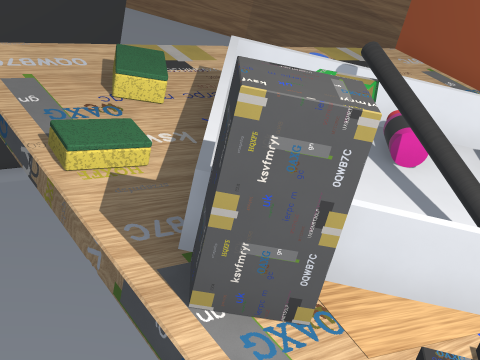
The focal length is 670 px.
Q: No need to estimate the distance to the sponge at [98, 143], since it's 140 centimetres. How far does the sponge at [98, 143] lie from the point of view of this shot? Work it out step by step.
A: Depth ~ 140.0 cm (as stated)
So the depth is 140.0 cm.
